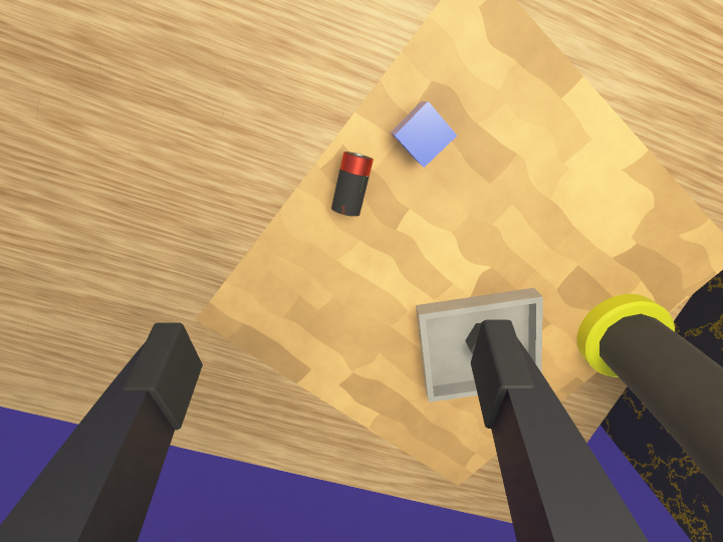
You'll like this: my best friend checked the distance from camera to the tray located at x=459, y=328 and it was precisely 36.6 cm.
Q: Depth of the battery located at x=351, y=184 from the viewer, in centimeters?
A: 29.5
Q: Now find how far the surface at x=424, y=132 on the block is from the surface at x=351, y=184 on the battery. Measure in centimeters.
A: 6.1
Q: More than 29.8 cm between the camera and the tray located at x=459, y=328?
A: yes
